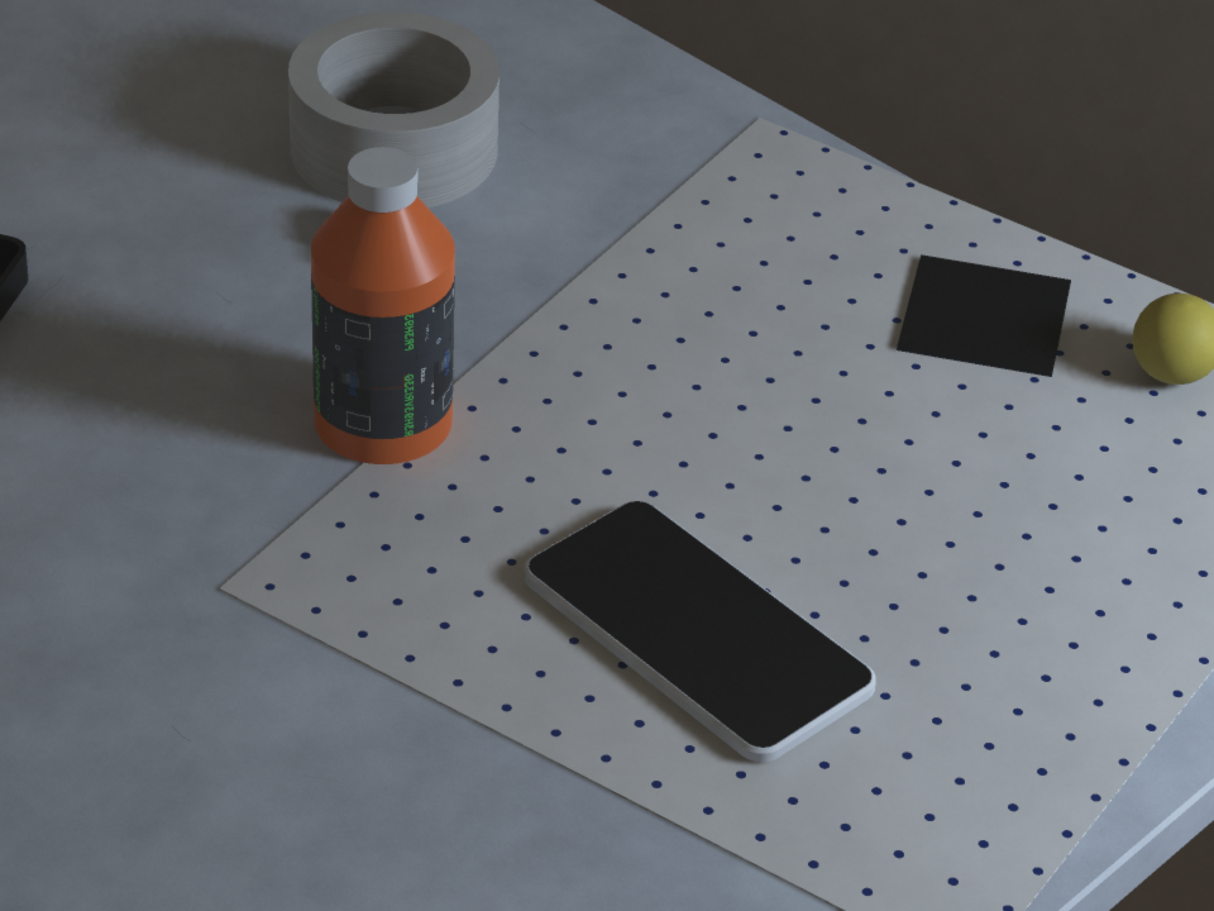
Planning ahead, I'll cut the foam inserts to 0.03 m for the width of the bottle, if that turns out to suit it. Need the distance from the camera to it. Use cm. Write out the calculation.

True size ≈ 6.2 cm
Endpoints: (311, 305), (453, 305)
Size in the image = 453 - 311 = 142 px
Focal length ≈ 3400 px
Depth = focal length · true size / size in the image = 3400 · 6.2 / 142 = 148.5 cm
